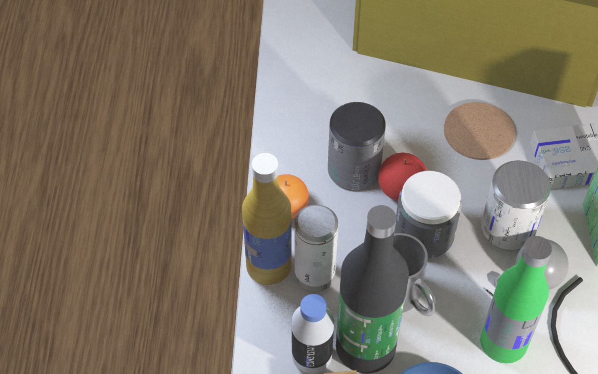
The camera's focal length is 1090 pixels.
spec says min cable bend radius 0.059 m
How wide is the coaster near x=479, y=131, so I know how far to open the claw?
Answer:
~0.101 m
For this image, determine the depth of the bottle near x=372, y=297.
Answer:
~1.192 m
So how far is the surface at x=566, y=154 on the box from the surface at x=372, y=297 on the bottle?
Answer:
~0.455 m
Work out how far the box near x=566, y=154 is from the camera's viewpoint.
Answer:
~1.501 m
